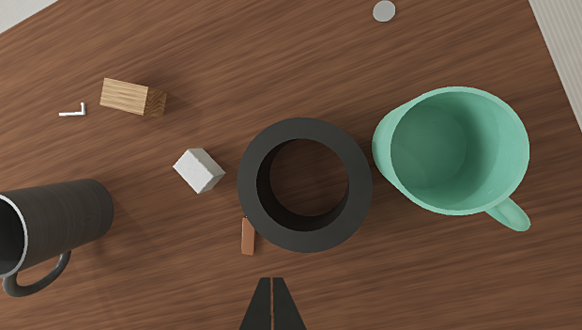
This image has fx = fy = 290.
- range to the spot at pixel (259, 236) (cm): 30.3
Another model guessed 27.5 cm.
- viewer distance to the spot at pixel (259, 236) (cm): 30.3
